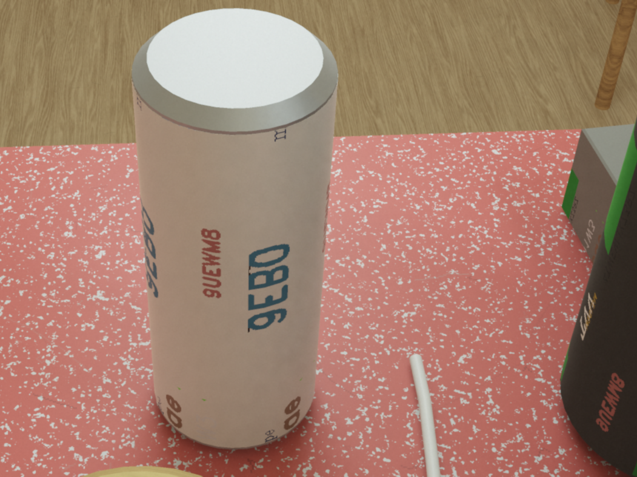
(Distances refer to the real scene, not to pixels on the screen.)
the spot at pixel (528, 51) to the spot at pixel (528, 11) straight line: 15 cm
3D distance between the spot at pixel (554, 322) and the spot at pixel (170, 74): 19.1 cm
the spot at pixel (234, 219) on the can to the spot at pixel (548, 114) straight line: 187 cm
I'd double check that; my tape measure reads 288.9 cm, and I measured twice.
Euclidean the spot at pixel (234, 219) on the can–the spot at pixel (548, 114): 288.9 cm
